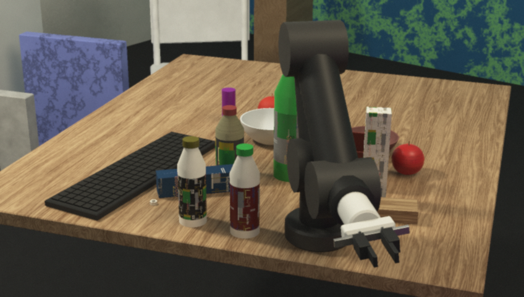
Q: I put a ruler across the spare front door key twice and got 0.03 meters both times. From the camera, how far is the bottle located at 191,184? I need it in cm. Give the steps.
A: Real span ~ 5.1 cm
Endpoints: (178, 181), (206, 181)
Span in the image = 206 - 178 = 28 px
Focal length ~ 810 px
Depth = focal length * real span / span in the image = 810 * 5.1 / 28 = 147.5 cm
